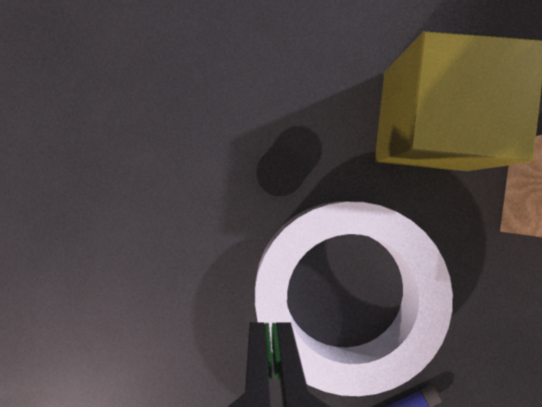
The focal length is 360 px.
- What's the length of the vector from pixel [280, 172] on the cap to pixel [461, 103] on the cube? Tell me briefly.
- Just about 10 centimetres.
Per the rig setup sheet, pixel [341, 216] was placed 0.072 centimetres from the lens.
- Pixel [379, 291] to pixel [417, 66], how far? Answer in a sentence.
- It comes to 14 centimetres.
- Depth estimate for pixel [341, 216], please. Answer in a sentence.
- 0.072 centimetres can't be right. It looks like about 21 centimetres.
